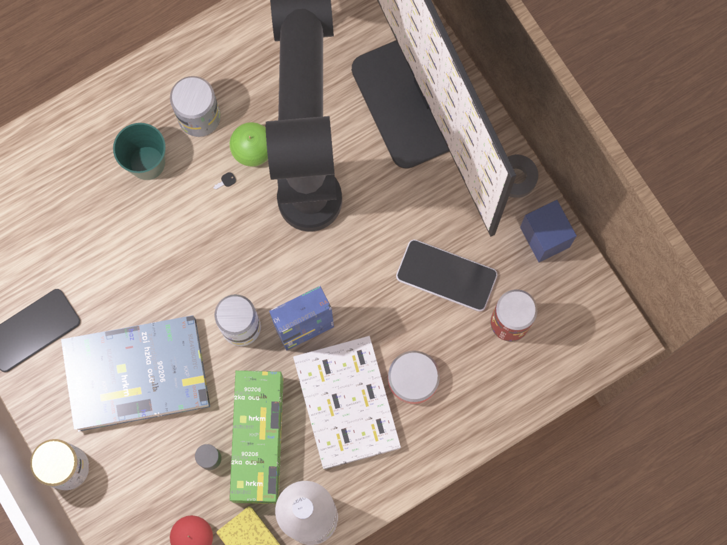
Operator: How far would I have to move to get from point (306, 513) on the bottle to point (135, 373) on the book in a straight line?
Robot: 0.47 metres
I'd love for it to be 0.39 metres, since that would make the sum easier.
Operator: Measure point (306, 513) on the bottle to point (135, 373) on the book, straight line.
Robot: 0.47 metres
